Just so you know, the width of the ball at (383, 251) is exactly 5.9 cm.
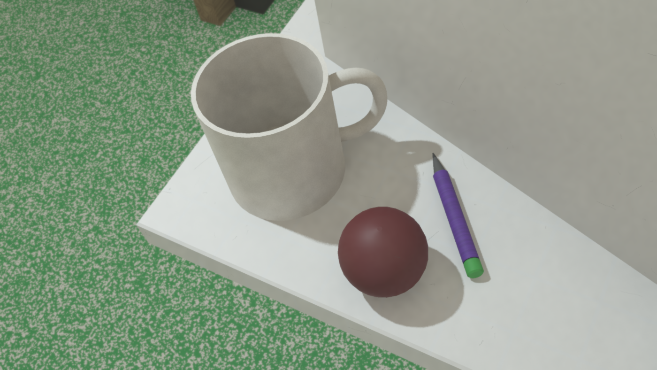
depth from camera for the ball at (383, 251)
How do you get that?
Real size ≈ 5.9 cm (as stated)
Opposite edges: (338, 252), (428, 252)
Size in the image = 428 - 338 = 90 px
Focal length ≈ 690 px
Distance = focal length × real size / size in the image = 690 × 5.9 / 90 = 45.2 cm
